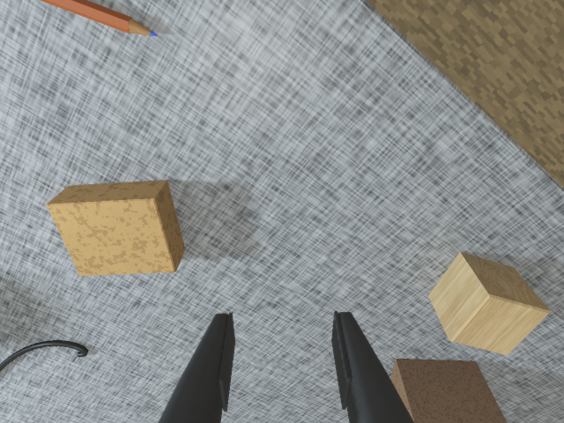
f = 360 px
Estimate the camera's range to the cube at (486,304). 0.222 metres
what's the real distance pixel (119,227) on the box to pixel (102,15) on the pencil 0.117 metres
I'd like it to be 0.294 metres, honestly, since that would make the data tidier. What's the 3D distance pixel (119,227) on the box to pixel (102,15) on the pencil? 0.117 metres
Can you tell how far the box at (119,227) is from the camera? 0.221 metres
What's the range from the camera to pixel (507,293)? 0.227 metres
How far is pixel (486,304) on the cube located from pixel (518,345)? 0.128 metres
